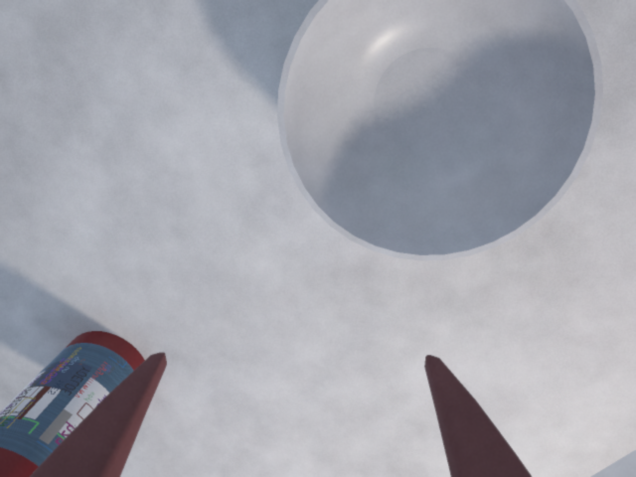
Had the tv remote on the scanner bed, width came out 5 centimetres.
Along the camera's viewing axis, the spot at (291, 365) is 35 centimetres out.
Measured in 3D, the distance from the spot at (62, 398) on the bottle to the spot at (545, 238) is 30 centimetres.
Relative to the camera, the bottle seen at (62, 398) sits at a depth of 30 centimetres.
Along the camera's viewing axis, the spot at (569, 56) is 21 centimetres out.
